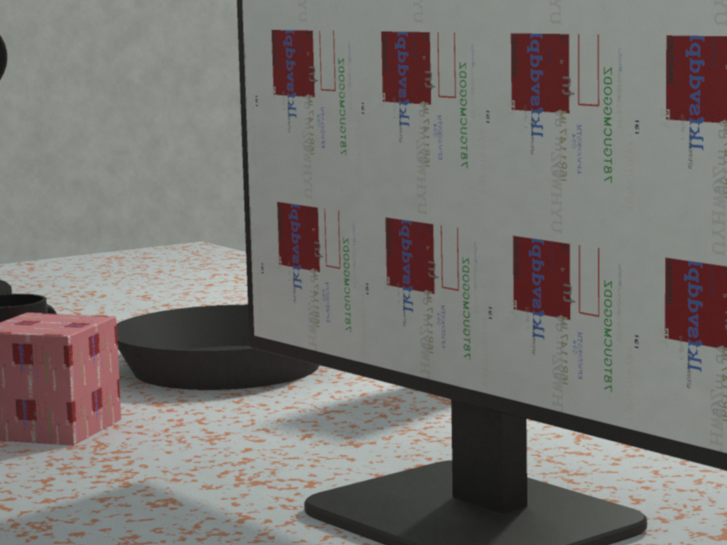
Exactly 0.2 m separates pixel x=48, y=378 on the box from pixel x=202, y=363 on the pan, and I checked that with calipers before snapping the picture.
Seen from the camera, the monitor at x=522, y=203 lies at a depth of 1.116 m.
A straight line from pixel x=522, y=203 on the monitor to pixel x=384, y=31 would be 0.176 m long.
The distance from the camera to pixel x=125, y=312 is 1.999 m.
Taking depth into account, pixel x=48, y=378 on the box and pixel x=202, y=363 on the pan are 0.2 m apart.
